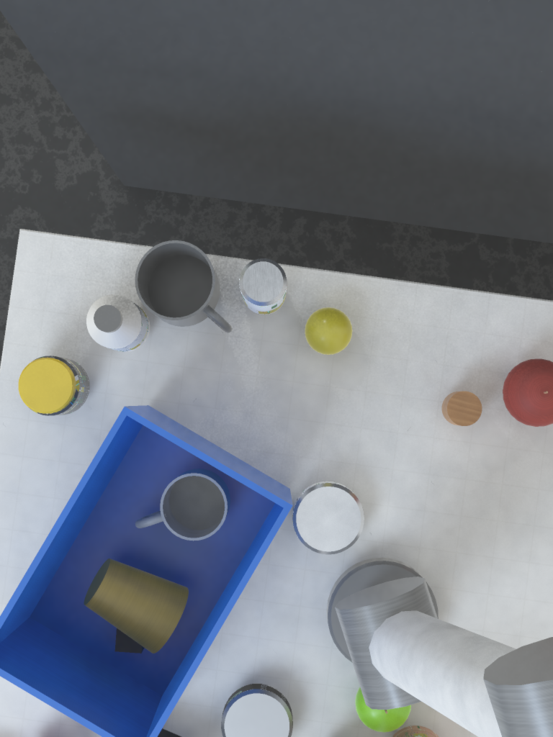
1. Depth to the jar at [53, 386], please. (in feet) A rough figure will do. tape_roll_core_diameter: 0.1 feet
4 feet.
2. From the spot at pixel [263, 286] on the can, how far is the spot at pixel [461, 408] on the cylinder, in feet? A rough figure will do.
1 foot.
